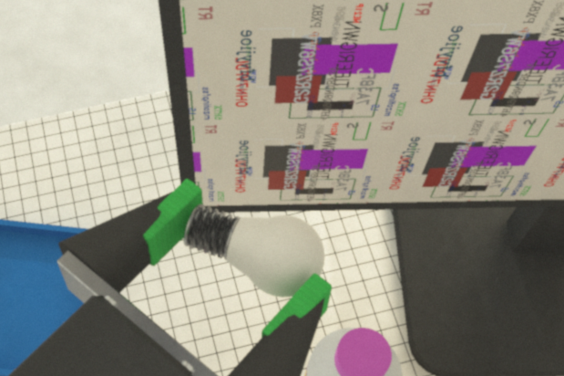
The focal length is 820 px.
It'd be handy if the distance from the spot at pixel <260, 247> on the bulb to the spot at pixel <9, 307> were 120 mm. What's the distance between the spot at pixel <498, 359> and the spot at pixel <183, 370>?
That's roughly 379 mm.
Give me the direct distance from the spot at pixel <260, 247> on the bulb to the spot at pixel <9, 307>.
Around 362 mm.
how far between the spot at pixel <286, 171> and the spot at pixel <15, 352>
Approximately 248 mm.
